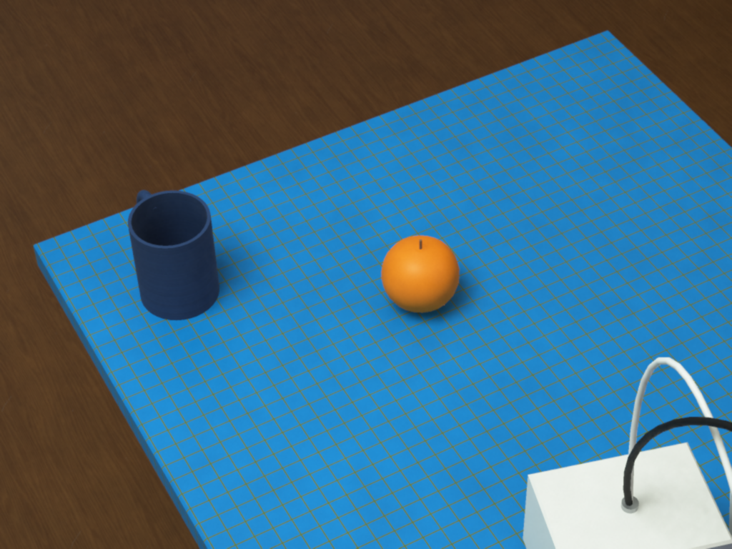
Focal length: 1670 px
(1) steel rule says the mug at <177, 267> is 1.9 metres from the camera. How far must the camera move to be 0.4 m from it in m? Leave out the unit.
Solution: 1.5
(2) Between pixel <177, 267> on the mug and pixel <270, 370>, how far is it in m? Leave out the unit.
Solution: 0.16
